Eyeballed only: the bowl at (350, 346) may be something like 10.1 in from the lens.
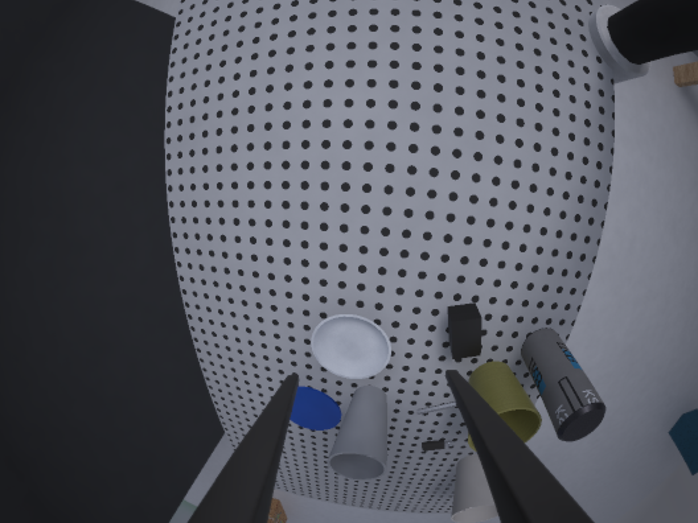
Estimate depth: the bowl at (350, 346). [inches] 12.7 in
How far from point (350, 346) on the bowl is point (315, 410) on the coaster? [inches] 5.5 in
